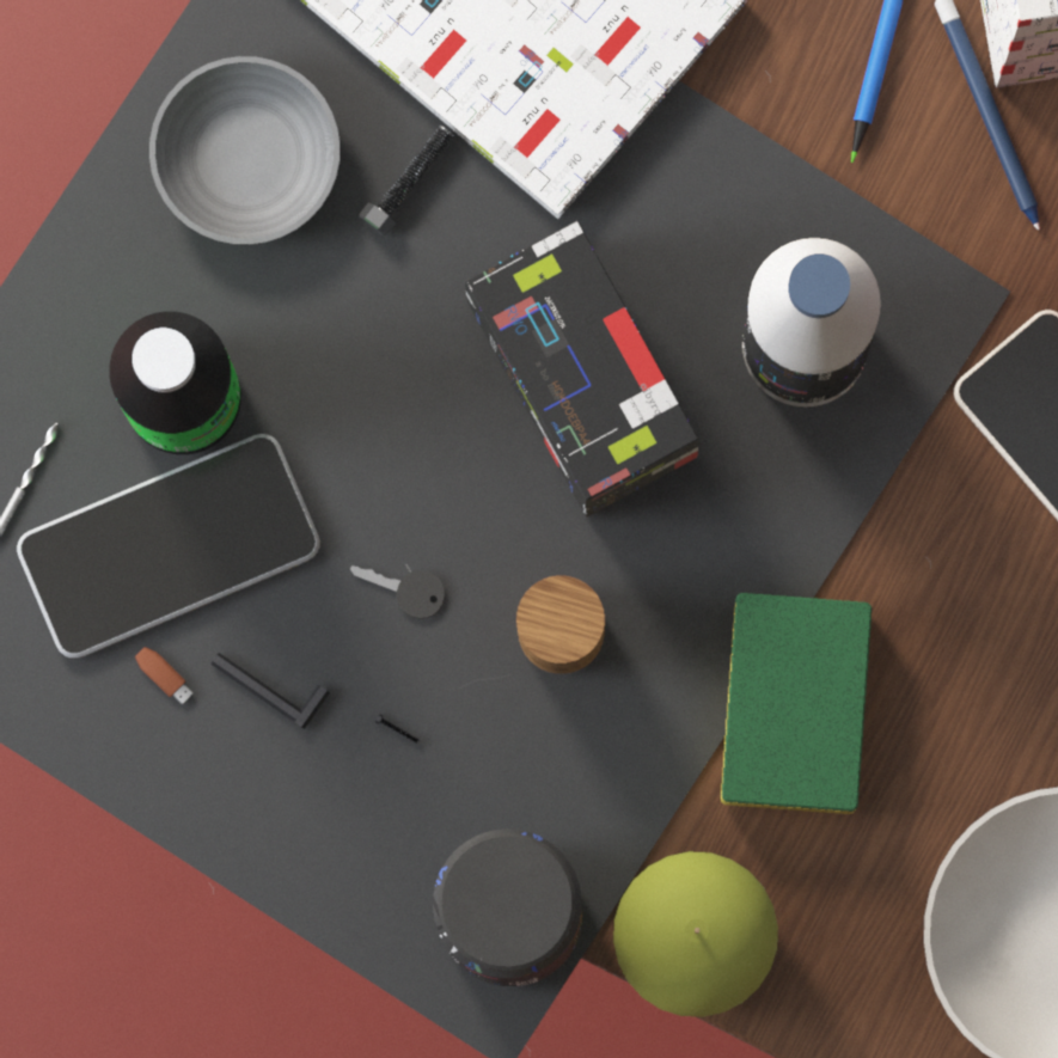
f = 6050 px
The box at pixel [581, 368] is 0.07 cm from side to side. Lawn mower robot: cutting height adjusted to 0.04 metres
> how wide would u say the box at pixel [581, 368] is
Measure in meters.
0.07 cm can't be right. It looks like about 0.07 metres.
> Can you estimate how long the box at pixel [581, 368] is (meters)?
Roughly 0.14 metres
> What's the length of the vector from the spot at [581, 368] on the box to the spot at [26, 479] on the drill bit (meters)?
Roughly 0.3 metres
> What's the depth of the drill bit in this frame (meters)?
Roughly 3.11 metres
